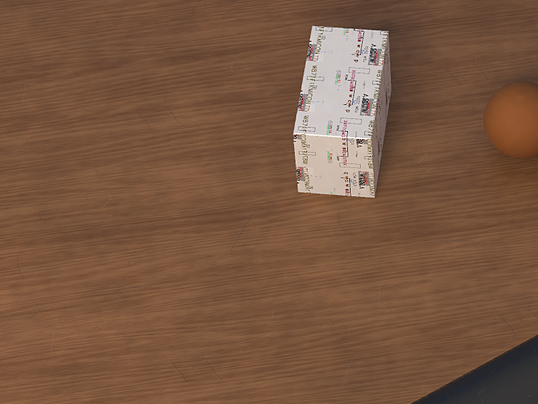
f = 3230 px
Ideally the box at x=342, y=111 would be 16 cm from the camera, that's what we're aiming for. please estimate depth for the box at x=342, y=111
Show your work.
Real size ≈ 14.5 cm
Edges: (329, 193), (355, 29)
Size in the image = √((355 − 329)² + (193 − 29)²) = 166 px
Distance from the camera = focal length × real size ÷ size in the image = 3230 × 14.5 ÷ 166 = 282.1 cm
